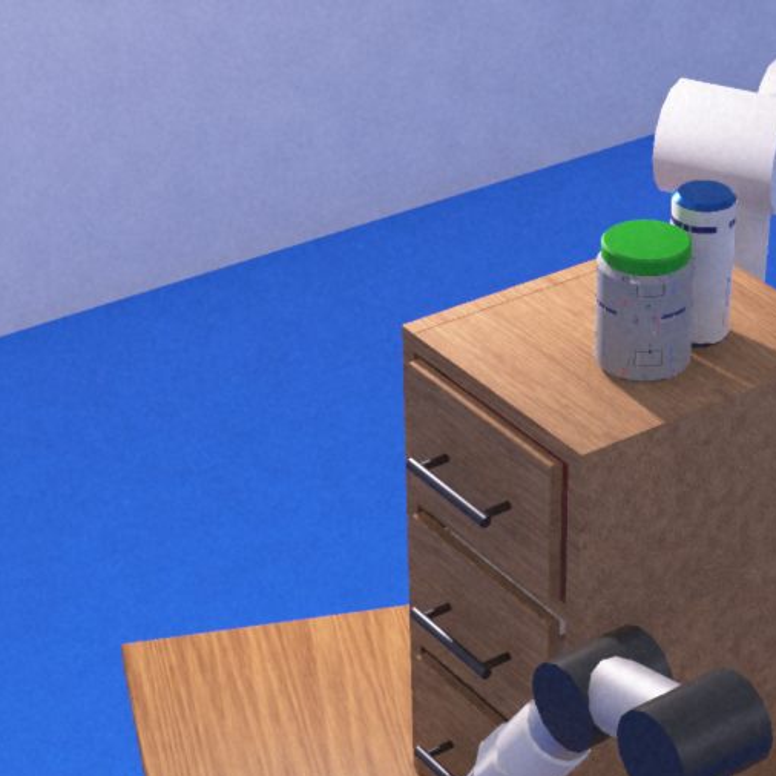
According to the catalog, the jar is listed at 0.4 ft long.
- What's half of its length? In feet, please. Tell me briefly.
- Going by the figure you gave, it's 0.2 ft.
